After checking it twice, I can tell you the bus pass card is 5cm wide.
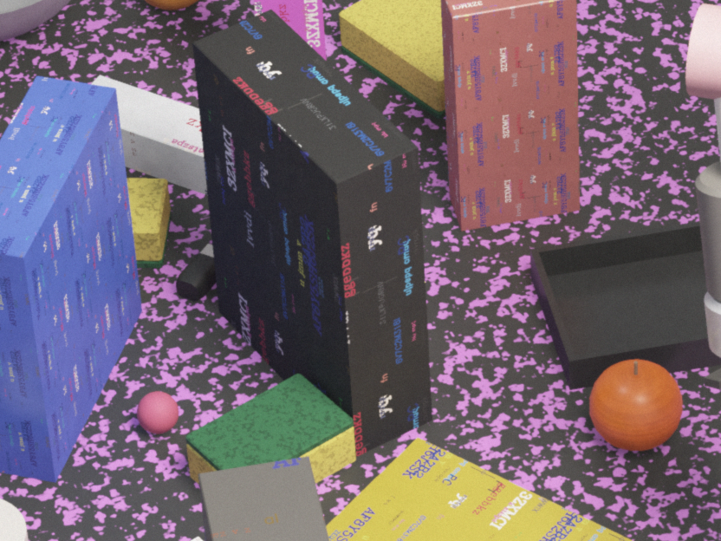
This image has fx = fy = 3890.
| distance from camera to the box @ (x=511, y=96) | 264cm |
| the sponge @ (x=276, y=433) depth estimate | 251cm |
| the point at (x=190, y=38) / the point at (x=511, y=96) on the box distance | 34cm |
